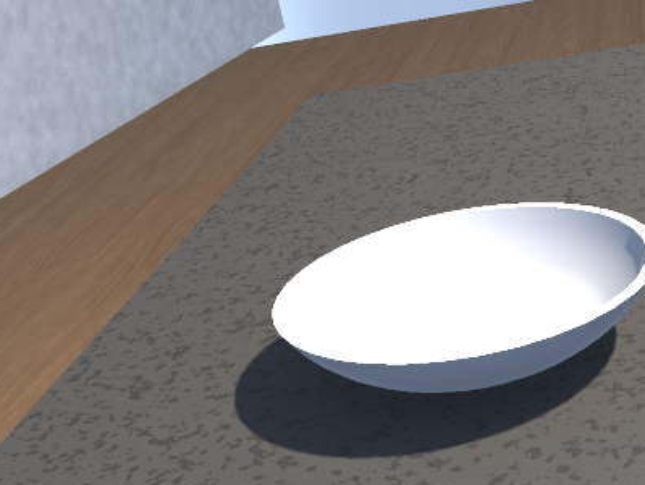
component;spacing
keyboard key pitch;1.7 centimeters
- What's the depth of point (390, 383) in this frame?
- Roughly 28 centimeters.
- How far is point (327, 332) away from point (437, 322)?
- Roughly 3 centimeters.
